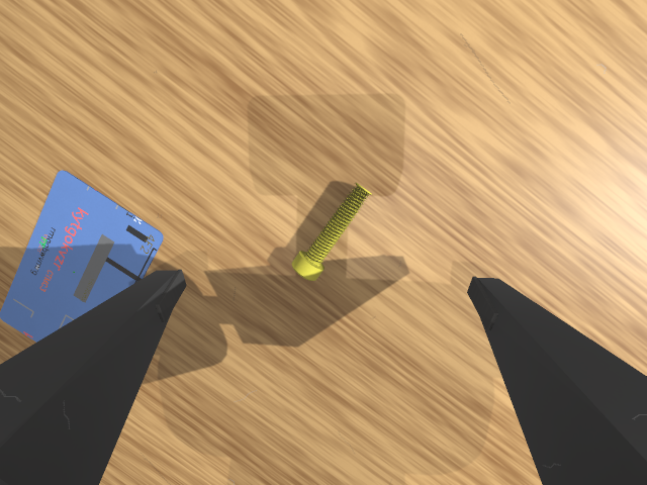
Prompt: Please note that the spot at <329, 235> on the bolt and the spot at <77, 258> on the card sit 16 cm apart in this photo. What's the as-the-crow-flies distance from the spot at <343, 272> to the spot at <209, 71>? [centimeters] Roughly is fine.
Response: 13

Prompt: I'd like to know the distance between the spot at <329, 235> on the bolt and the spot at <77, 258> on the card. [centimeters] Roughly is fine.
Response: 16

